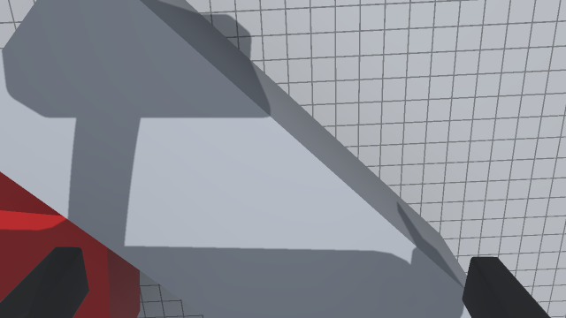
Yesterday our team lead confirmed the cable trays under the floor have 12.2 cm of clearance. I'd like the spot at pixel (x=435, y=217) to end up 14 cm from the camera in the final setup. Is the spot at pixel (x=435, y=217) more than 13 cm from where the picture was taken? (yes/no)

yes

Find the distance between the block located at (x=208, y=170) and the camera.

11.9 cm

